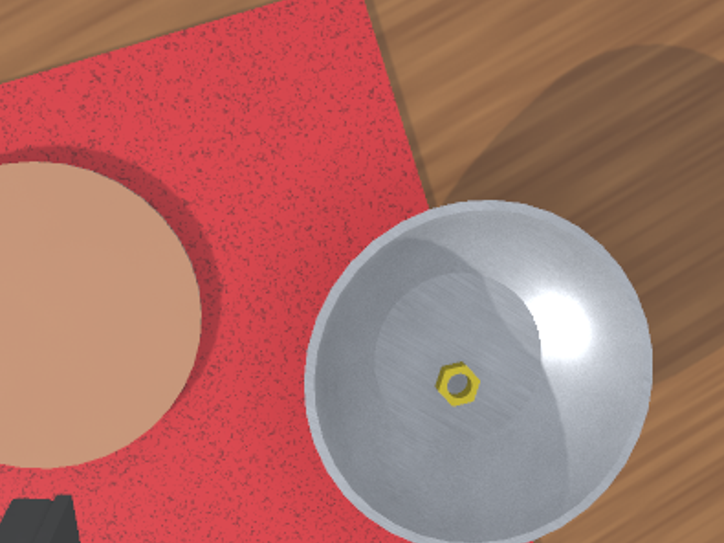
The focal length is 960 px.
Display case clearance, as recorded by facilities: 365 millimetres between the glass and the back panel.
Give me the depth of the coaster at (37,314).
~307 millimetres
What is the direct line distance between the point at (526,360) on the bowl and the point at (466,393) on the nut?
~25 millimetres
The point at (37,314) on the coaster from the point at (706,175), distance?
~231 millimetres
